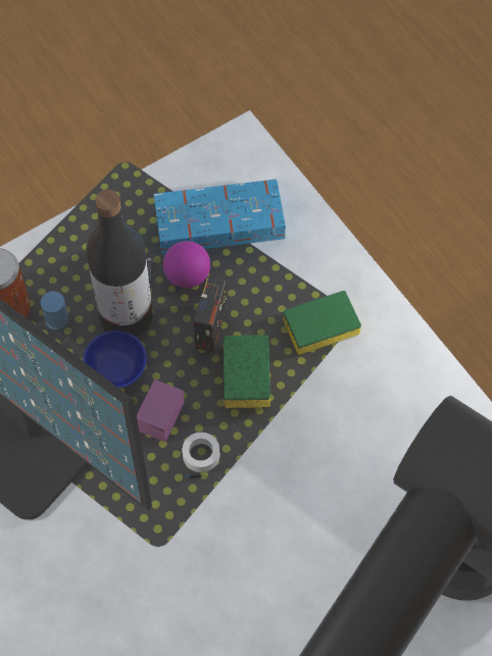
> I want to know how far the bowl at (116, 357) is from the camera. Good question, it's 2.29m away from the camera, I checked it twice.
2.29m
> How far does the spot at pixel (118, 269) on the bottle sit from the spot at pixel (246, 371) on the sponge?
0.28m
